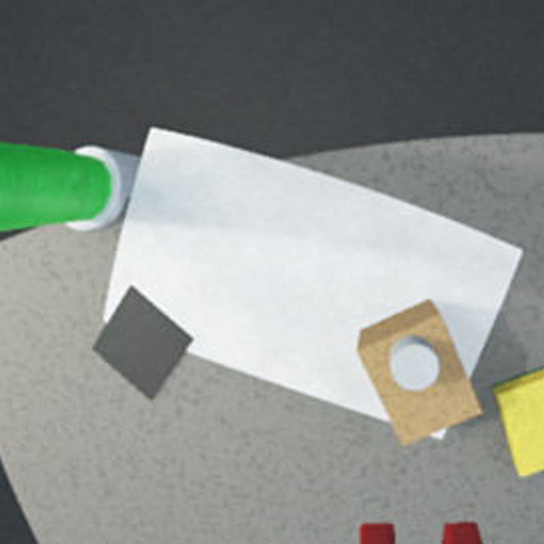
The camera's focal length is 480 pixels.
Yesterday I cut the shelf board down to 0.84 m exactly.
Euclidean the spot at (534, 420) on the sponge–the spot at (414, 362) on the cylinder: 0.183 m
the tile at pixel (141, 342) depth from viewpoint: 0.517 m
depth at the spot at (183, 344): 0.507 m
